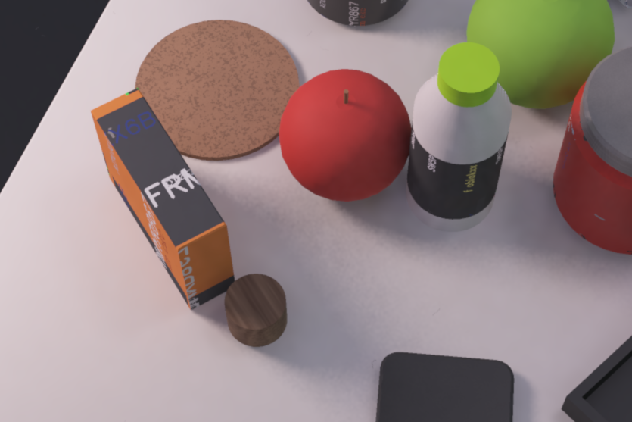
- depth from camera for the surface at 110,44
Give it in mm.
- Looks like 846 mm.
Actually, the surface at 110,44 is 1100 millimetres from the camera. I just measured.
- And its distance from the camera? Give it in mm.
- From what you told me, 1100 mm.
